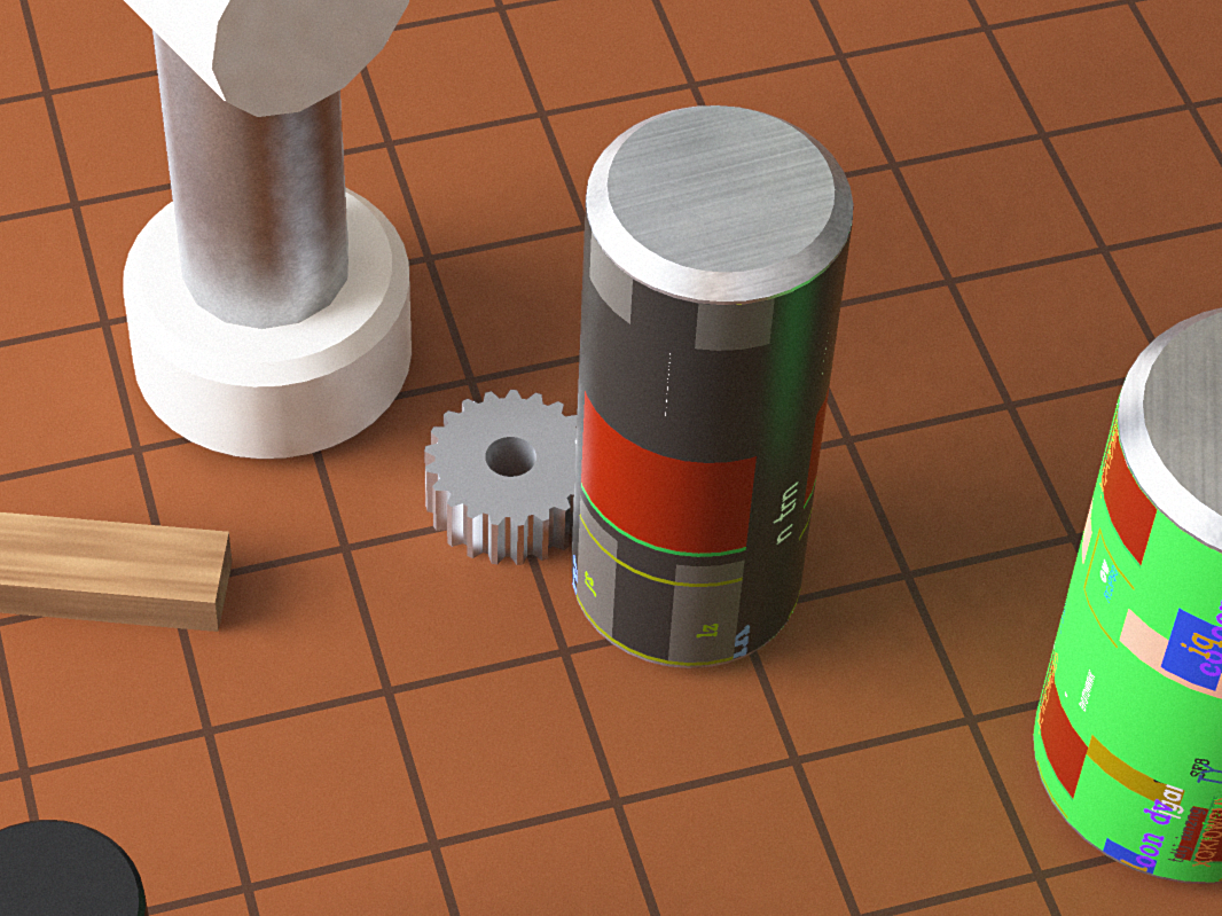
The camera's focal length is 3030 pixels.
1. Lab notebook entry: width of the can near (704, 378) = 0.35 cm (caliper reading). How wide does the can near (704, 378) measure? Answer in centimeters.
That 0.35 cm doesn't fit this picture. I'd estimate 5.2 cm.
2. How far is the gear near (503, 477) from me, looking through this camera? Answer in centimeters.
I'd say 70.3 cm.
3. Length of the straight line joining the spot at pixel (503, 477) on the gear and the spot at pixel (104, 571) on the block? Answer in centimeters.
About 9.4 cm, straight-line.
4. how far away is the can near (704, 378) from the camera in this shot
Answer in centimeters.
60.3 cm or so.
